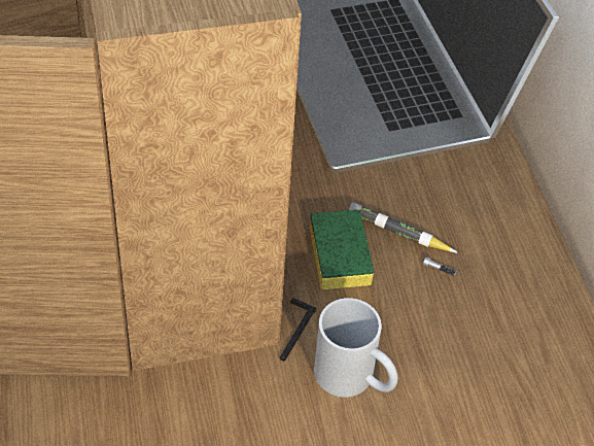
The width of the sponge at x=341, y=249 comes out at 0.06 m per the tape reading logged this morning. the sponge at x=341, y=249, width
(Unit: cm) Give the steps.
Actual span = 6.0 cm (from the question)
There's nothing to calculate: the width is 6.0 cm.
